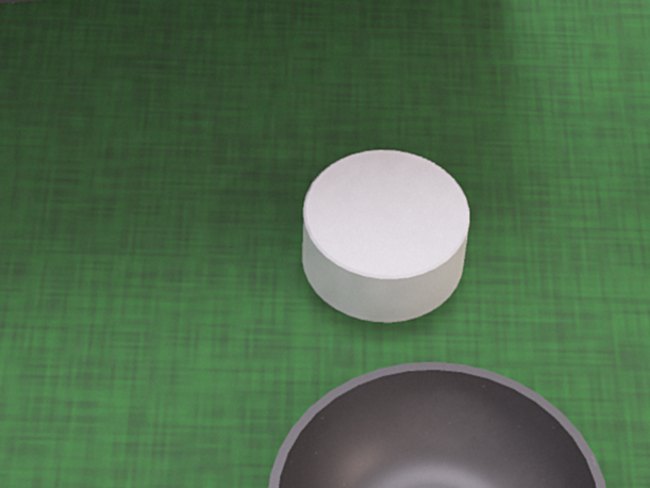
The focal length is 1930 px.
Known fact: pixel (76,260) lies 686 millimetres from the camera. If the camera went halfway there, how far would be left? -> 343 millimetres
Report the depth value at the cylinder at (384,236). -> About 663 millimetres
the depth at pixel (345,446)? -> About 625 millimetres
